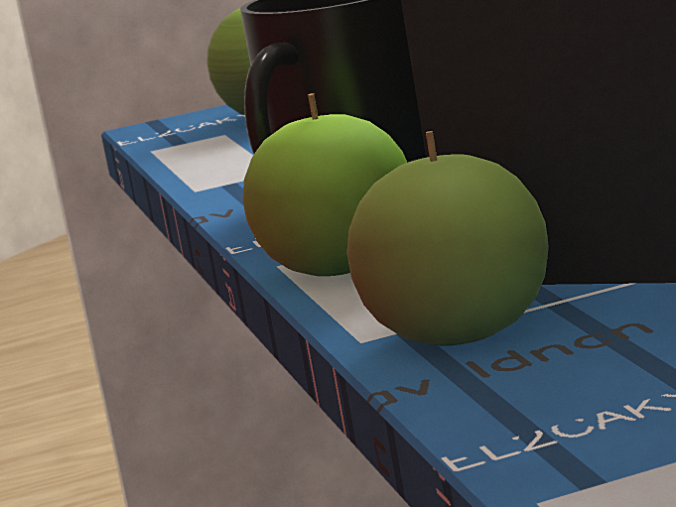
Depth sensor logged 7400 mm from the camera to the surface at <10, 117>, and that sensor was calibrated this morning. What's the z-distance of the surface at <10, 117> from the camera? 7400 mm
